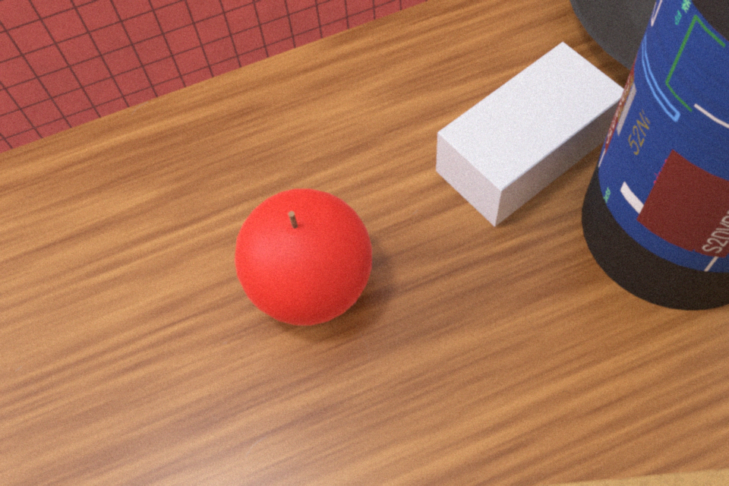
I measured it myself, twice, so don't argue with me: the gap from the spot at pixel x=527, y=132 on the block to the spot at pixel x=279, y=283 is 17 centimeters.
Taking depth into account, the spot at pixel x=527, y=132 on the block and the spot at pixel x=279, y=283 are 17 centimeters apart.
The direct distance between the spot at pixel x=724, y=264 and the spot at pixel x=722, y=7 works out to 15.6 centimeters.
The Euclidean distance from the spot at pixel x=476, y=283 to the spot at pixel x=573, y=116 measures 11.3 centimeters.
